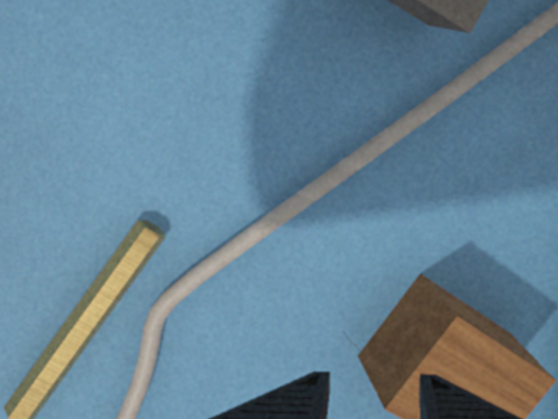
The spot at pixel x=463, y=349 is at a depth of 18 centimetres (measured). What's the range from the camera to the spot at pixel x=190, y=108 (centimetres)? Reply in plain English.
The camera is separated from the spot at pixel x=190, y=108 by 18.2 cm.
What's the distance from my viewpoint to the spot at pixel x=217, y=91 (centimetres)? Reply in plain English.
The spot at pixel x=217, y=91 sits 18.2 cm from the camera.
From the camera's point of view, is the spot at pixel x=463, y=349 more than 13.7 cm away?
Yes
